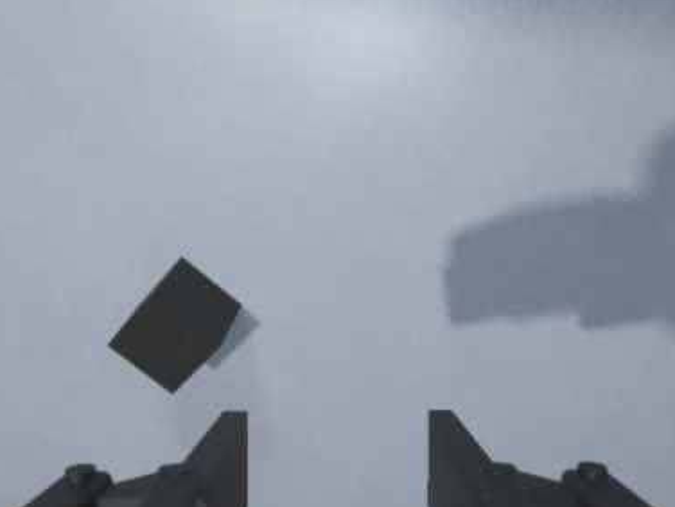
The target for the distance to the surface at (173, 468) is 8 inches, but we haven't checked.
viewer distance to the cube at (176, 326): 11 inches
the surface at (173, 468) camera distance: 4 inches
